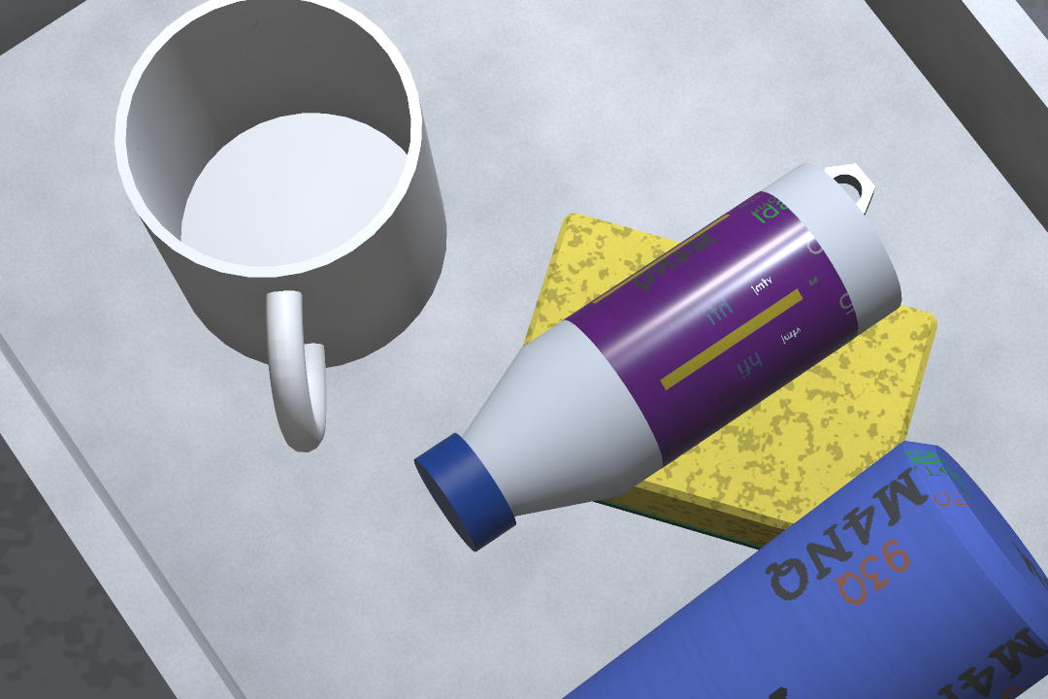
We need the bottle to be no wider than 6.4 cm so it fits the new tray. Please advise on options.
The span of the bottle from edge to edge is 4.8 cm.
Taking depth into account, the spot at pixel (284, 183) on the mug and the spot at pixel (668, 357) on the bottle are 16.4 cm apart.
